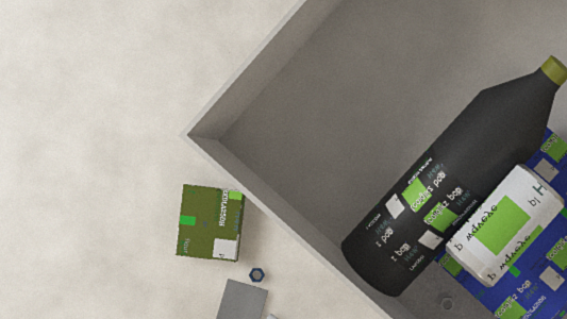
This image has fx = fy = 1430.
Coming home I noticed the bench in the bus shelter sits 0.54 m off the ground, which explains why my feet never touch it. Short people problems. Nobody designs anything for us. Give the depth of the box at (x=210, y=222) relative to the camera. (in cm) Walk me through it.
Real size ≈ 7.1 cm
Edges: (179, 219), (240, 226)
Apparent size = sqrt((240 - 179)^2 + (226 - 219)^2) = 61 px
Depth = focal length * real size / apparent size = 1430 * 7.1 / 61 = 166.4 cm
